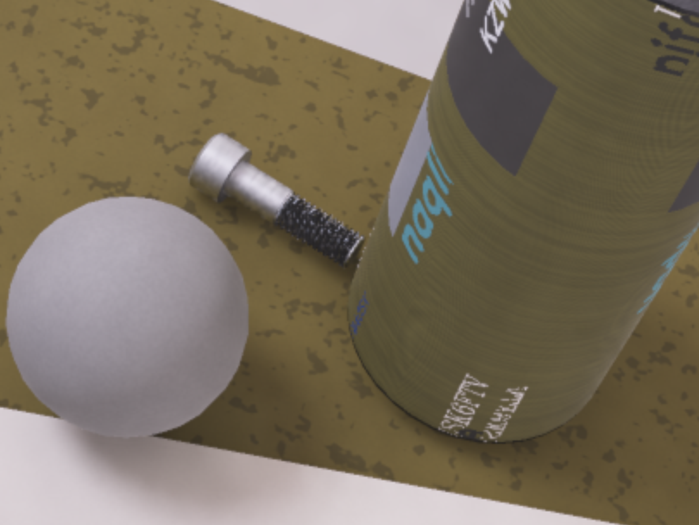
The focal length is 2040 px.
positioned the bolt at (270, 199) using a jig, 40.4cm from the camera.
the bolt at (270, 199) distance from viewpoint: 40.4cm.
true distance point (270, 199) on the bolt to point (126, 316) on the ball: 6.8cm.
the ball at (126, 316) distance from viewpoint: 34.4cm.
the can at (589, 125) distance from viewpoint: 31.1cm.
